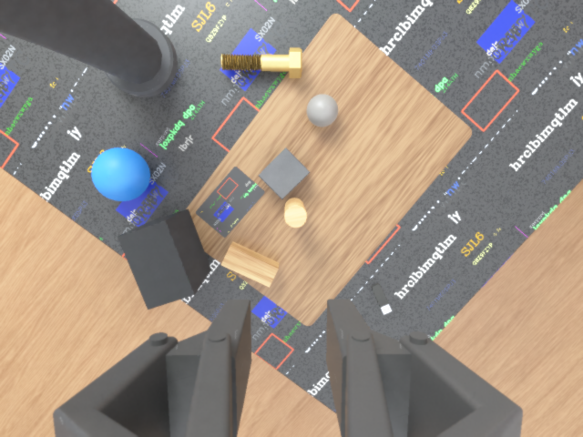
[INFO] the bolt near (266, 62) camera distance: 17.6 in
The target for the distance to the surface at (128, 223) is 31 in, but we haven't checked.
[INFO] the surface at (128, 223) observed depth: 19.8 in
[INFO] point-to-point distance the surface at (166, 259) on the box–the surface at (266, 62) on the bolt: 10.4 in
